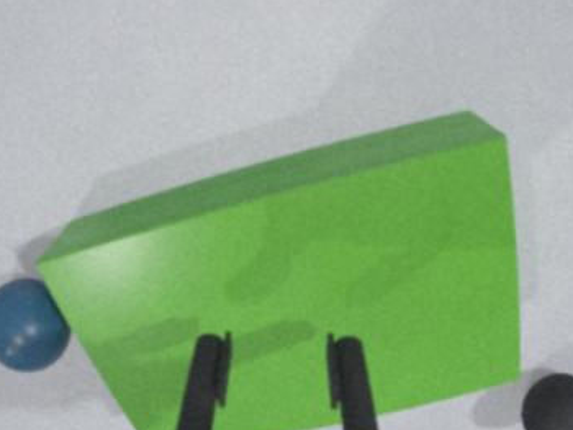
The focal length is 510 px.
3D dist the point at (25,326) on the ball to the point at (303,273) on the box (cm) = 11.6
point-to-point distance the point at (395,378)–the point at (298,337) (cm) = 4.4
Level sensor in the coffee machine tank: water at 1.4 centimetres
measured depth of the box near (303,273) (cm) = 17.1
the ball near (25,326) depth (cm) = 18.5
